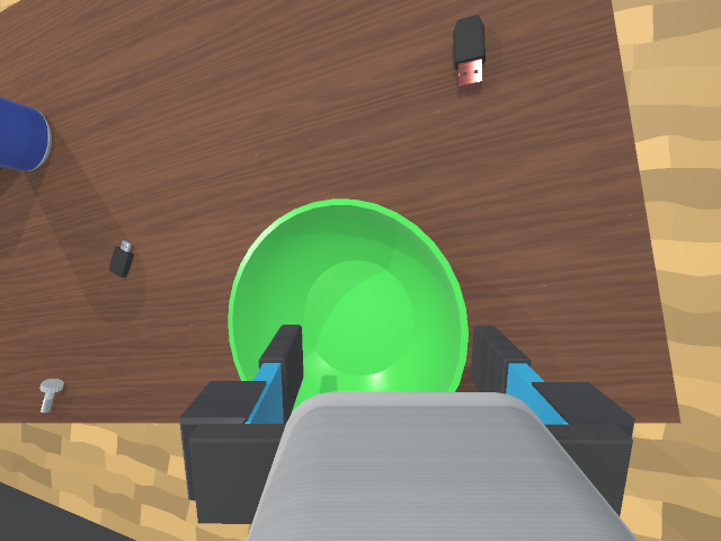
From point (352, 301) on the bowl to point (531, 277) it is 9.8 centimeters.
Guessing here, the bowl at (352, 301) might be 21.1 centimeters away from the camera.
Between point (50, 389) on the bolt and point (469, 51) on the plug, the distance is 38.2 centimeters.
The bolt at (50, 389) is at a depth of 27.7 centimeters.
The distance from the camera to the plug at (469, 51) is 17.8 centimeters.
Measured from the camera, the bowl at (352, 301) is 20.4 centimeters away.
